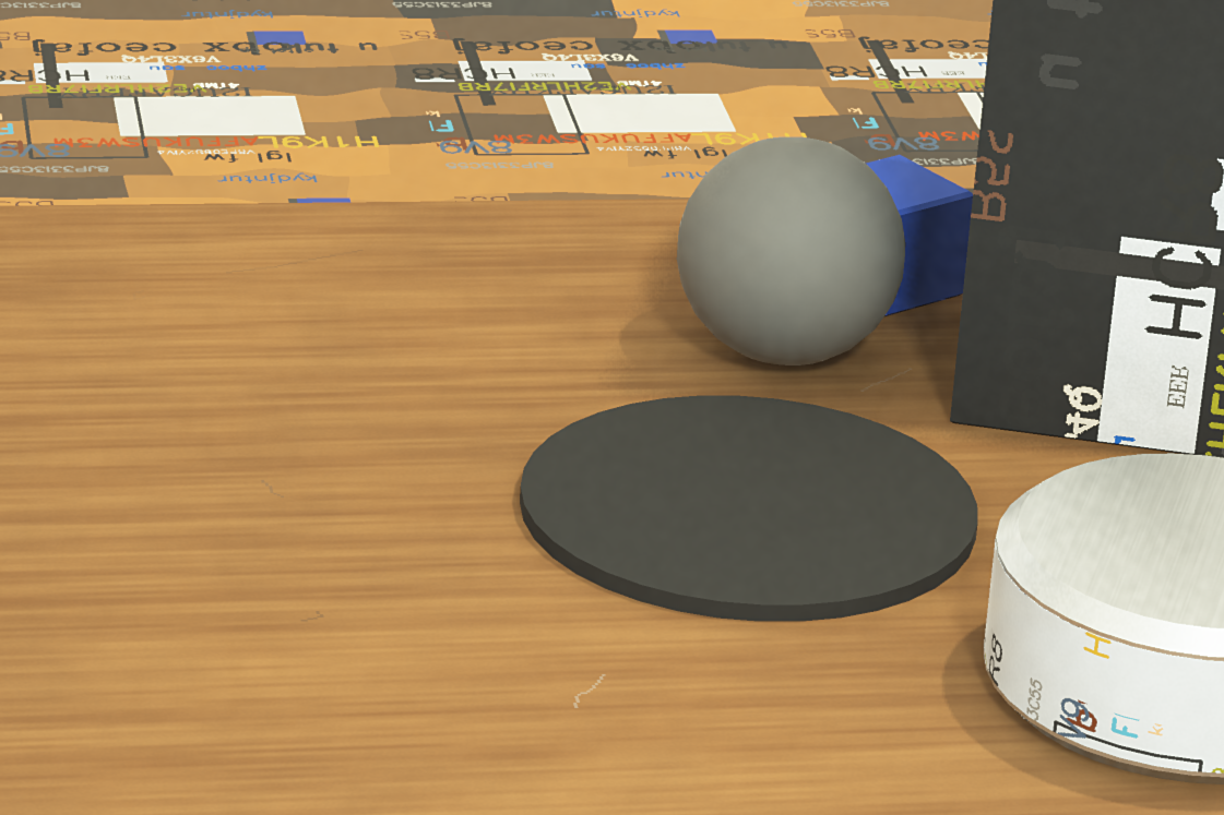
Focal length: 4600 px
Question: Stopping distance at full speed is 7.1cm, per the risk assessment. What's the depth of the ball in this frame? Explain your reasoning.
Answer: Actual size: about 5.2 cm
Edge pixels: (677, 250), (904, 250)
Apparent size = 904 - 677 = 227 px
Distance from the camera = focal length * actual size / apparent size = 4600 * 5.2 / 227 = 105.4 cm
